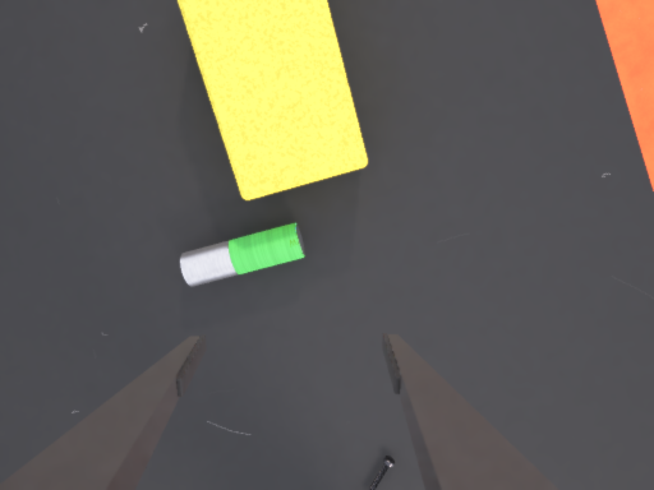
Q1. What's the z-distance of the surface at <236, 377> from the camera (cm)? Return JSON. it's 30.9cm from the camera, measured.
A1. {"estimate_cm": 30.9}

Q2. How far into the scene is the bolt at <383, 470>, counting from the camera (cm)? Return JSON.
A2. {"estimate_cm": 32}

